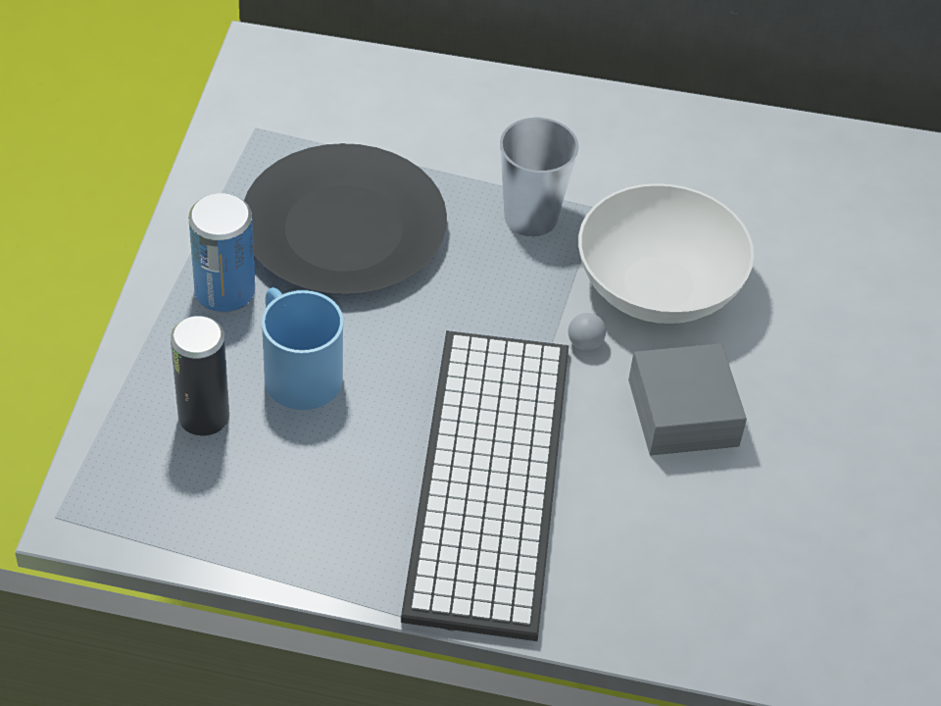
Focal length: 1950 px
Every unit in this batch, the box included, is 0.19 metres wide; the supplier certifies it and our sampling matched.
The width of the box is 0.19 metres.
